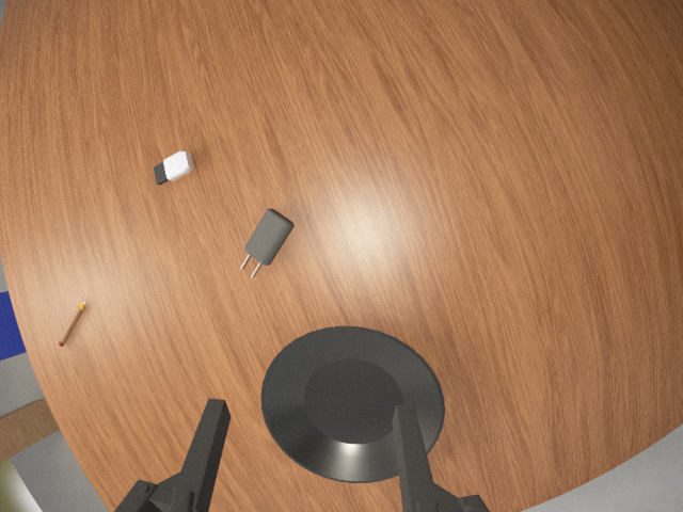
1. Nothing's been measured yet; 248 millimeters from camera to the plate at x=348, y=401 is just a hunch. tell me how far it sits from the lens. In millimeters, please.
299
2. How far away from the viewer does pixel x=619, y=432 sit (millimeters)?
256
